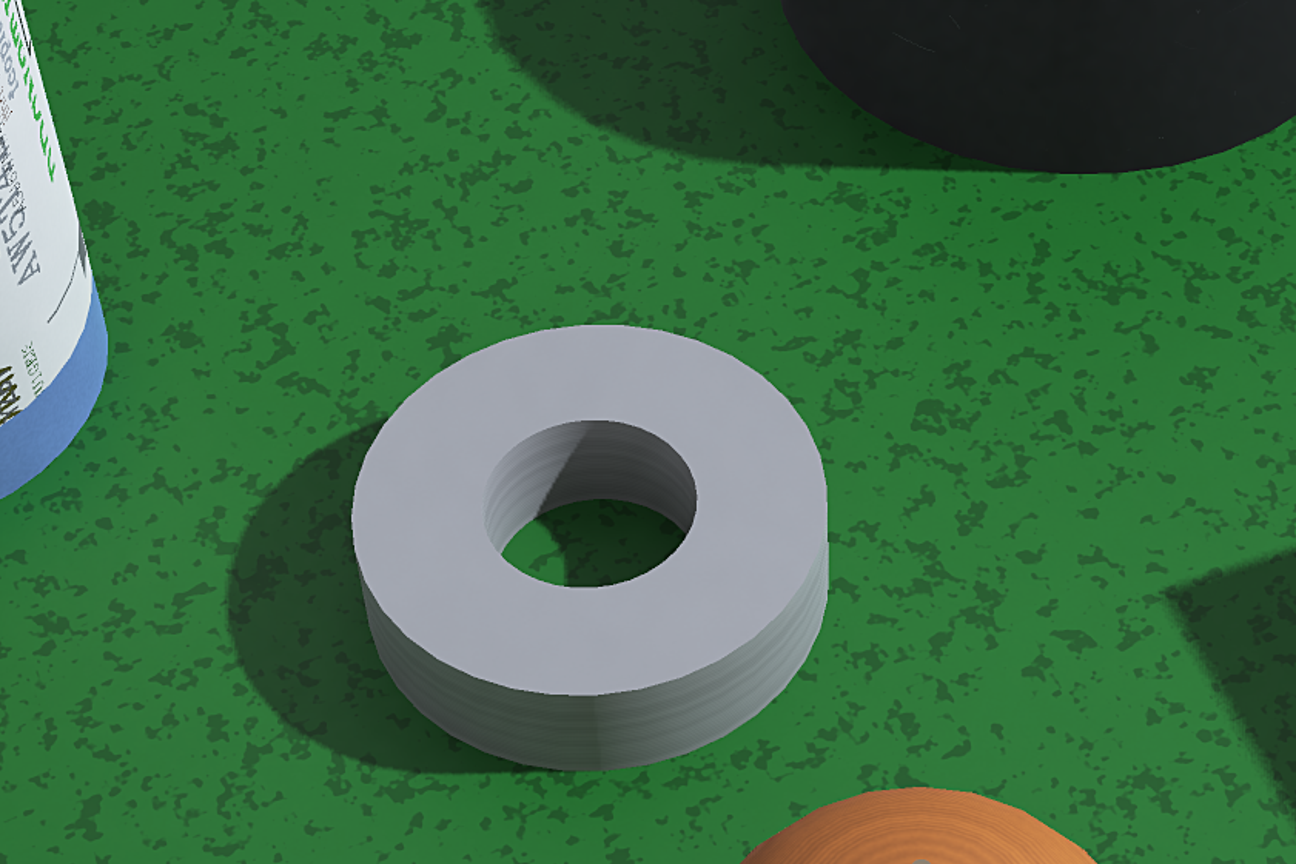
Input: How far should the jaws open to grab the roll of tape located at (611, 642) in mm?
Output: 69 mm
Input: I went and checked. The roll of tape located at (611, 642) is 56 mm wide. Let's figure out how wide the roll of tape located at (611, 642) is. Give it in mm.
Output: 56 mm
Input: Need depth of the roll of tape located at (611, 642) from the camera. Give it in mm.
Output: 408 mm
